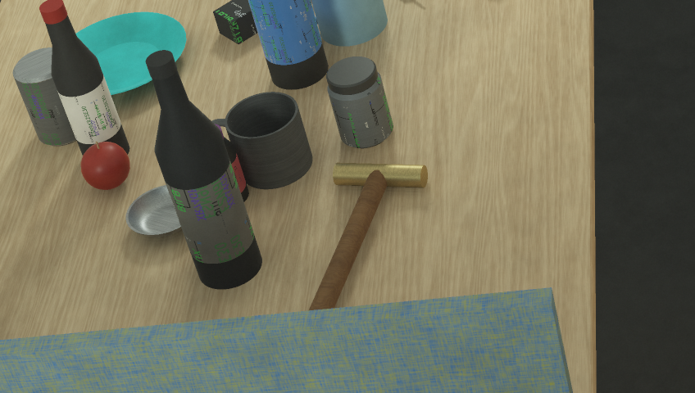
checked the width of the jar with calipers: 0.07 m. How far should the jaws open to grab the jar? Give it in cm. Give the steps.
True size = 7.0 cm (your figure)
So the width is 7.0 cm.
